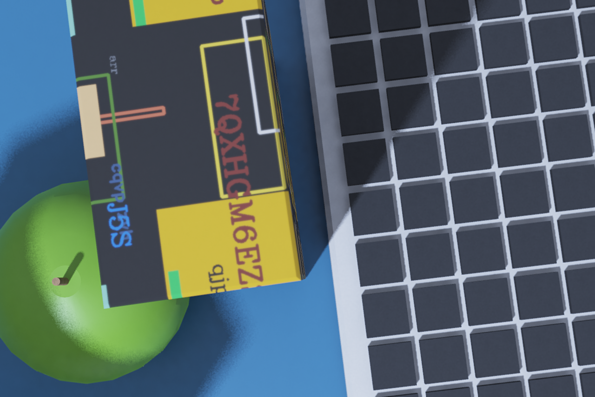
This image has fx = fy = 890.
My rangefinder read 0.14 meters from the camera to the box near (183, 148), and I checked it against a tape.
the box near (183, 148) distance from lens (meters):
0.14
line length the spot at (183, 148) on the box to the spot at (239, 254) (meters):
0.019
